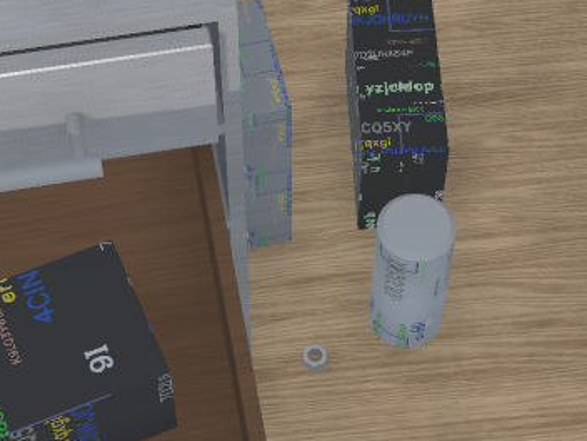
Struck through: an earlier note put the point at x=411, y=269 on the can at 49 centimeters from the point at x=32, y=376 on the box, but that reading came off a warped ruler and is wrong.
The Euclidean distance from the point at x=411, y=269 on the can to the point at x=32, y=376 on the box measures 37.1 centimeters.
